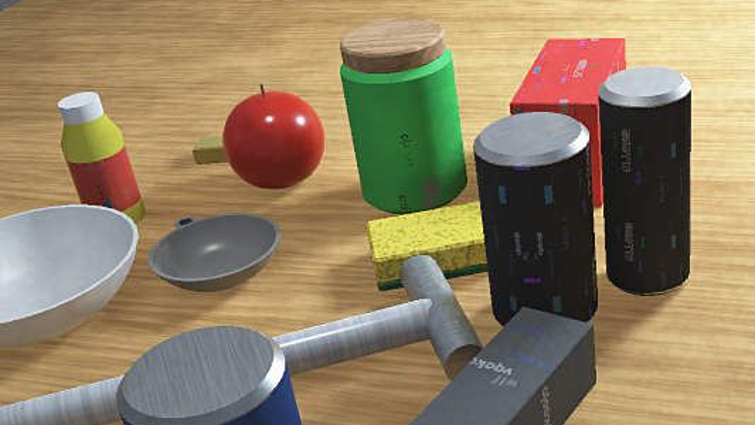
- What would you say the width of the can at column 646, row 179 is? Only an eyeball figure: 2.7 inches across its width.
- about 2 inches
